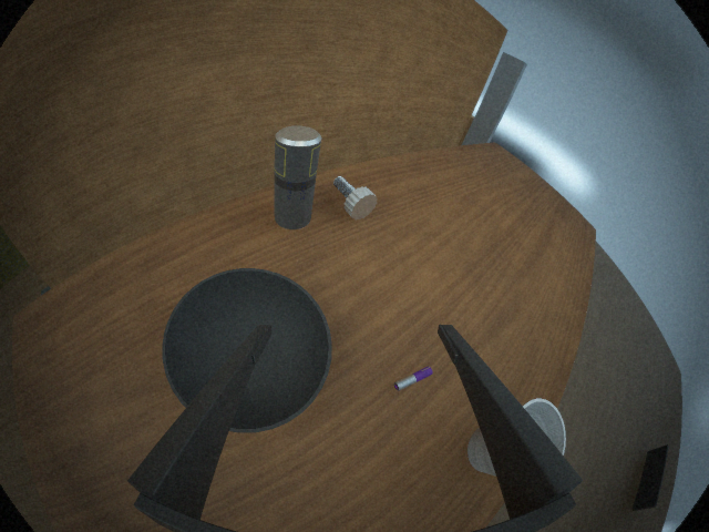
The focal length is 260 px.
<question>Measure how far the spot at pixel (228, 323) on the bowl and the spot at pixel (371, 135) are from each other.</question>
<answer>around 0.644 metres</answer>
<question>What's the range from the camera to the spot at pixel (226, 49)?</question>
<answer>around 0.284 metres</answer>
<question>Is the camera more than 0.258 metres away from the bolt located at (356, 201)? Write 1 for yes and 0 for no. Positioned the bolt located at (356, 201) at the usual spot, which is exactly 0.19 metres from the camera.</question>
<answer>0</answer>
